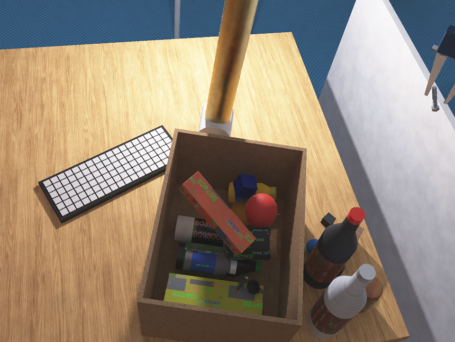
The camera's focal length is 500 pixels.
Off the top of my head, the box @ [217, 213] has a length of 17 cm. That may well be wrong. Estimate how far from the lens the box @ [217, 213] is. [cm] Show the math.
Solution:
Physical span ≈ 18.3 cm
Opposite edges: (188, 179), (246, 248)
Apparent span = √((246 - 188)² + (248 - 179)²) = 90 px
Distance = focal length × physical span / apparent span = 500 × 18.3 / 90 = 101.7 cm
